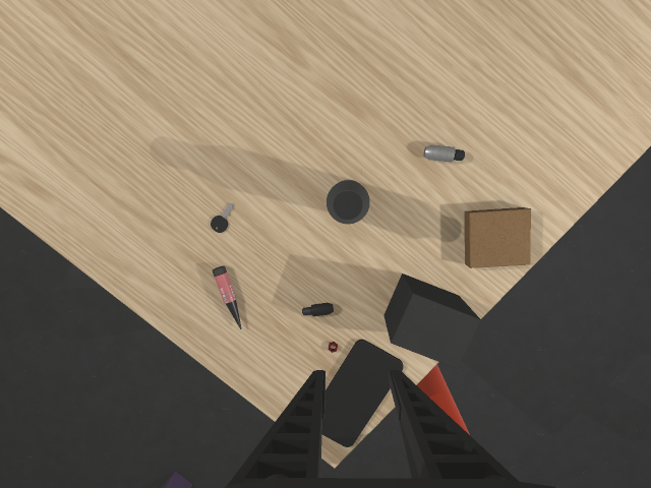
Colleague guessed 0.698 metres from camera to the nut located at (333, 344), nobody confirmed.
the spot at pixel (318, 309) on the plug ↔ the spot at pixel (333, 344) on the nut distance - 0.059 metres
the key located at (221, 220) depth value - 0.545 metres
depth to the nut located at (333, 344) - 0.563 metres
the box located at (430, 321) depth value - 0.456 metres
